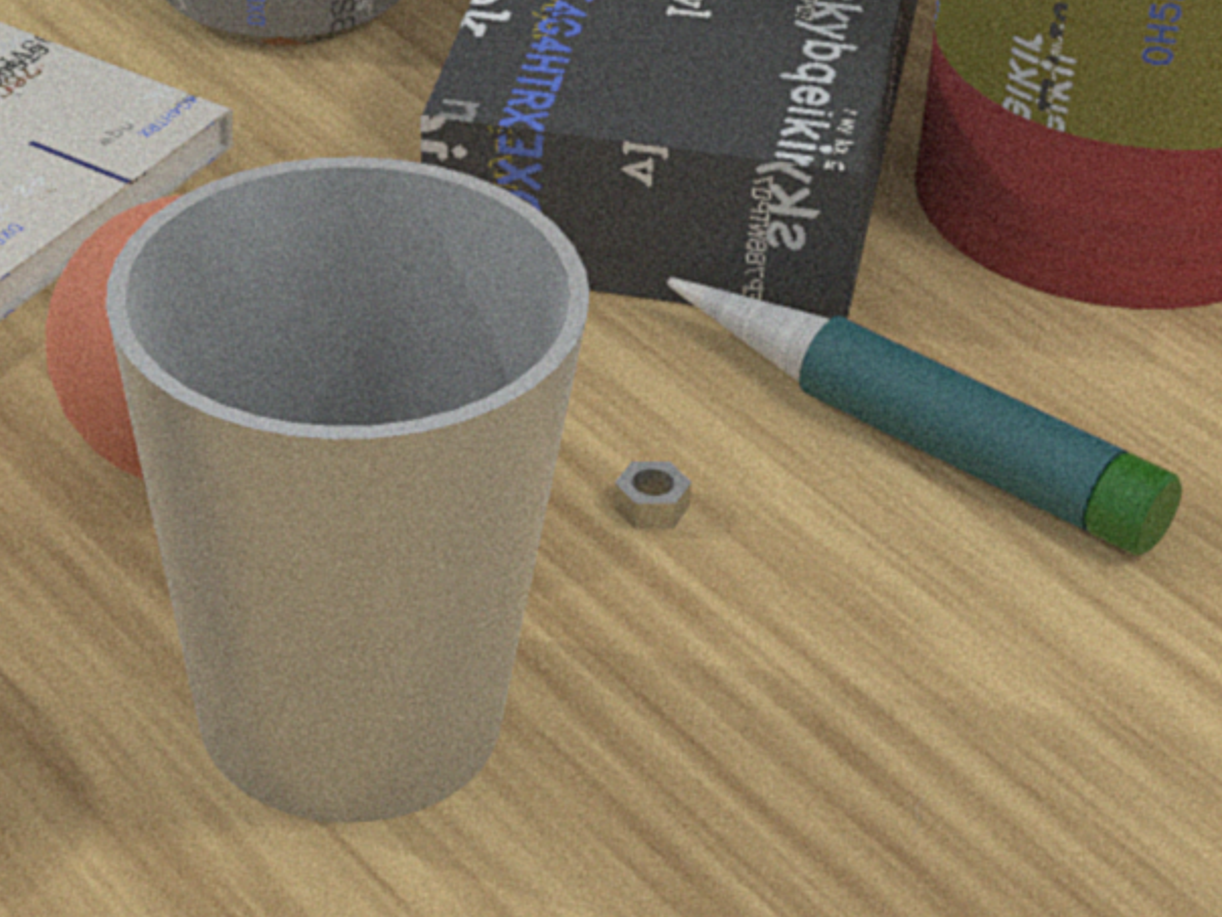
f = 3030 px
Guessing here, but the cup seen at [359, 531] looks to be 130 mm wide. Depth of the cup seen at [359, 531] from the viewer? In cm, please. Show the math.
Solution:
Physical span: about 6.8 cm
Edges: (136, 442), (540, 527)
Apparent span = sqrt((540 - 136)^2 + (527 - 442)^2) = 413 px
Distance from the camera = focal length * physical span / apparent span = 3030 * 6.8 / 413 = 49.9 cm
